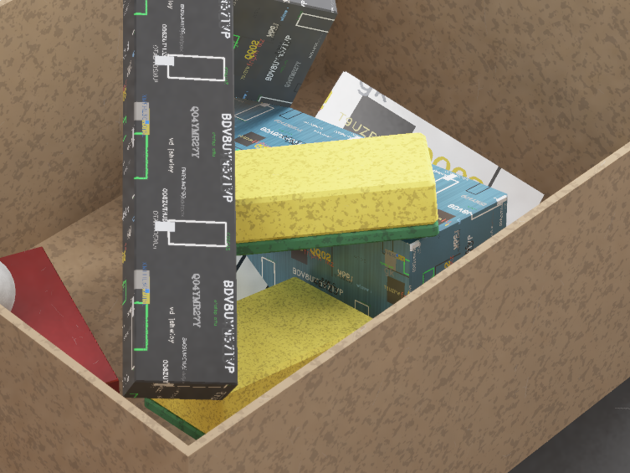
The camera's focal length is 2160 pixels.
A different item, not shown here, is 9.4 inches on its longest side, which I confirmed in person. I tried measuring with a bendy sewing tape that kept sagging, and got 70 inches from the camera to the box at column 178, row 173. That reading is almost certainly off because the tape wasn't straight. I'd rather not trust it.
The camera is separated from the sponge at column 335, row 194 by 39 inches.
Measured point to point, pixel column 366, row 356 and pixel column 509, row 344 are 5 inches apart.
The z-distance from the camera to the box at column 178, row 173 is 38 inches.
